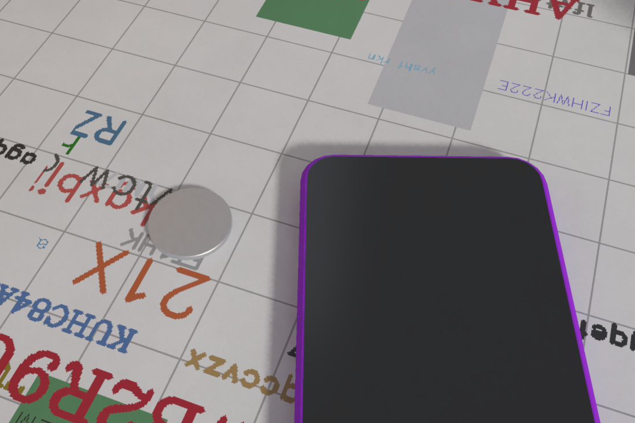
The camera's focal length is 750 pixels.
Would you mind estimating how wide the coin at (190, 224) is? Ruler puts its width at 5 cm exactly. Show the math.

True size = 5.0 cm (your figure)
Answer: 5.0 cm
